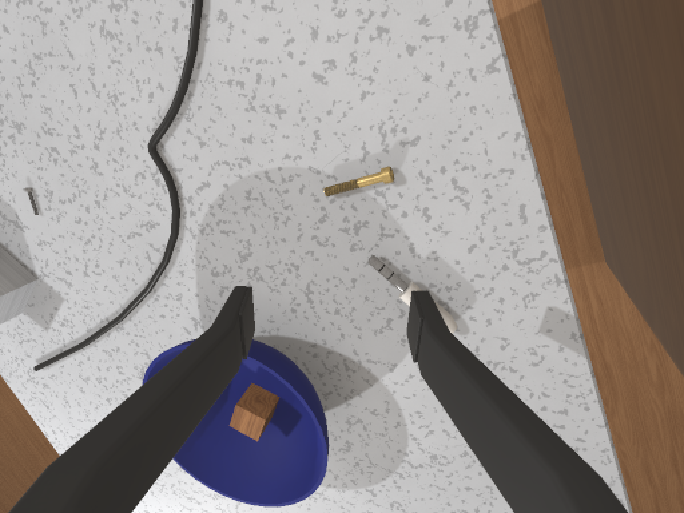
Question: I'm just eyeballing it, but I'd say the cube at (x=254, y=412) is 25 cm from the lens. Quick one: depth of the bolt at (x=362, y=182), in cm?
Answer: approx. 24.1 cm

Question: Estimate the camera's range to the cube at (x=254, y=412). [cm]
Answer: approx. 31.4 cm

